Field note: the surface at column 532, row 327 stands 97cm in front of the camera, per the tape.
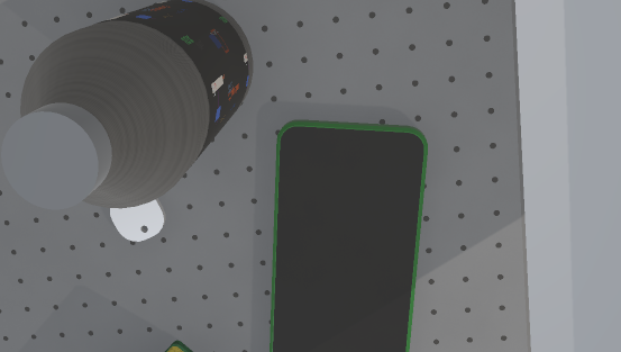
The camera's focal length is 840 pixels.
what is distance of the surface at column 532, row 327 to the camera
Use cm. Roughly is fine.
Using the given value, 97cm.
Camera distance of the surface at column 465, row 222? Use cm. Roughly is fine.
33cm from the camera.
